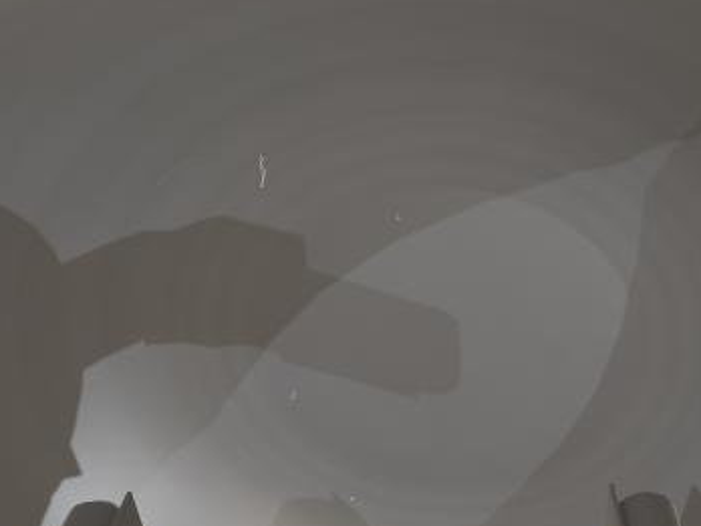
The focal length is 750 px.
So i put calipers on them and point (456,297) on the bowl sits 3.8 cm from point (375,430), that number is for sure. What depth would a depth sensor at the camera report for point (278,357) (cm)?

15 cm

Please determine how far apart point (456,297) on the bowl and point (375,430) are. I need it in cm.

3.8 cm

